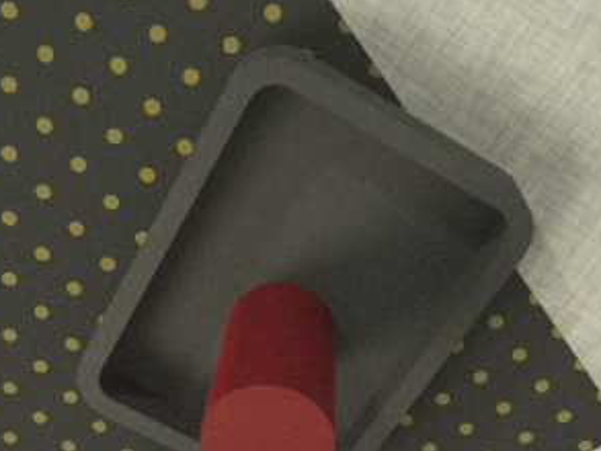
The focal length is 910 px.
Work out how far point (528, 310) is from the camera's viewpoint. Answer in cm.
Around 27.4 cm
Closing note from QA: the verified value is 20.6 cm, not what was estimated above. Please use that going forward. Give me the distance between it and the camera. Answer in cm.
20.6 cm
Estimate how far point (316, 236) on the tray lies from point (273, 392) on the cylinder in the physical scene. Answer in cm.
Around 4.6 cm
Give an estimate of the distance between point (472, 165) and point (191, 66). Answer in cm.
Around 6 cm
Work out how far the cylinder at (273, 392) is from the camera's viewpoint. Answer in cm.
Around 16.3 cm
